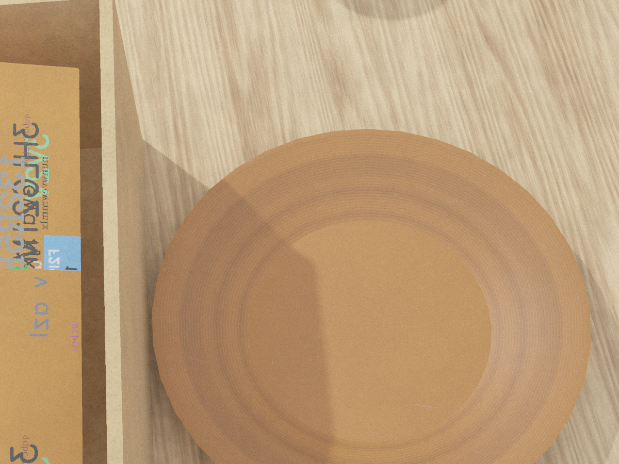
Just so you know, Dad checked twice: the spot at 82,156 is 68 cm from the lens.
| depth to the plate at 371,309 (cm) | 63.5 |
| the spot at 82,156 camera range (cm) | 68 |
